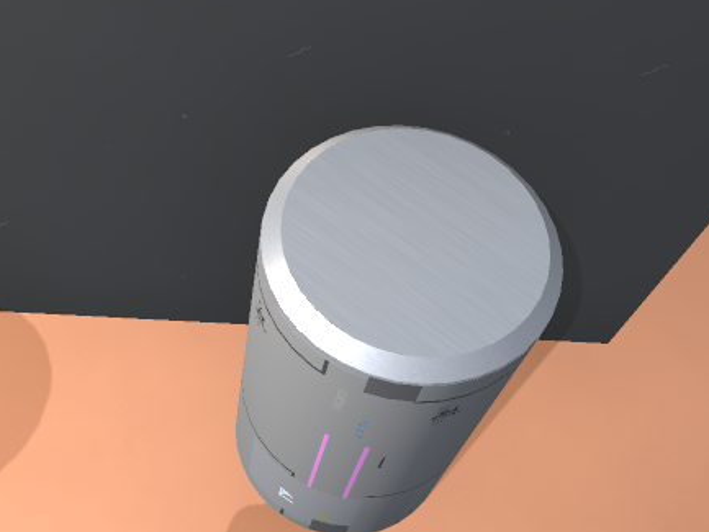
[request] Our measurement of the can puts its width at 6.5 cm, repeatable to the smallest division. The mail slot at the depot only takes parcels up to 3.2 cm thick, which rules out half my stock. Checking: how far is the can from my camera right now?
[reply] 20.9 cm
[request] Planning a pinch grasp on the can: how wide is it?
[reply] 6.5 cm
